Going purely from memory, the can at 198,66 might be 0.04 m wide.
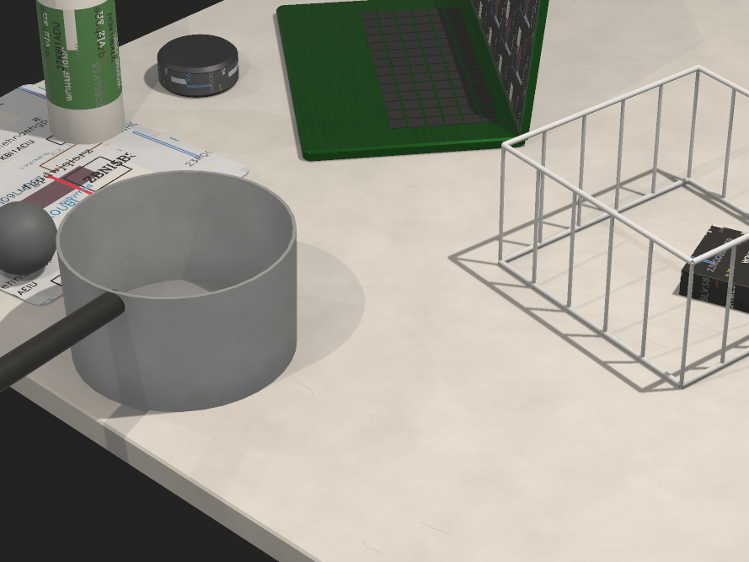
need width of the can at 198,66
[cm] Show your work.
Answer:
Distance ≈ 212.6 cm
Edges: (157, 68), (237, 63)
Apparent size = √((237 − 157)² + (68 − 63)²) = 80 px
Focal length ≈ 2030 px
Real size = distance × apparent size ÷ focal length = 212.6 × 80 ÷ 2030 = 8.4 cm
